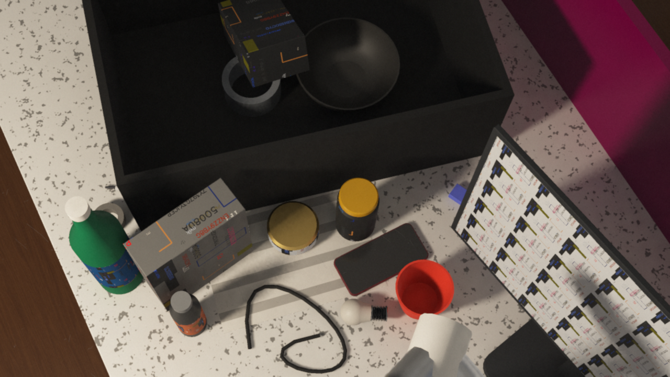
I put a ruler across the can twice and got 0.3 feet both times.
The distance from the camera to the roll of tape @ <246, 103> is 5.5 feet.
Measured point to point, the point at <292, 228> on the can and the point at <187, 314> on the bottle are 0.8 feet apart.
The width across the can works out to 0.3 feet.
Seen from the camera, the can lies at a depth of 5.3 feet.
